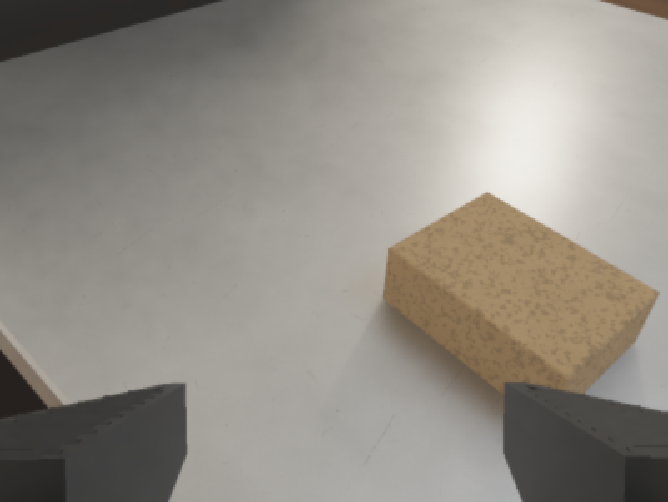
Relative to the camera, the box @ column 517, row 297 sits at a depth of 26.1 centimetres.
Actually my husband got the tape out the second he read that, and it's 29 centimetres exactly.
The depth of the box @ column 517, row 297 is 29 centimetres.
